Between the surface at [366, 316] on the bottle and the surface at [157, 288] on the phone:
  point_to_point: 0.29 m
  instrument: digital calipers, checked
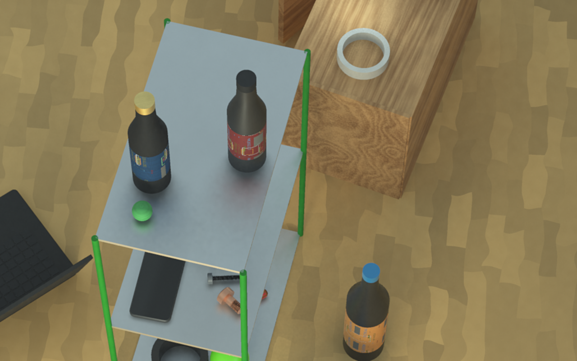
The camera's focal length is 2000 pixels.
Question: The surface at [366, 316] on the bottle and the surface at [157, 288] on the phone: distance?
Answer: Between the surface at [366, 316] on the bottle and the surface at [157, 288] on the phone, the distance is 0.29 m.

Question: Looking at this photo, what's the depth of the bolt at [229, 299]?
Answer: Seen from the camera, the bolt at [229, 299] lies at a depth of 2.51 m.

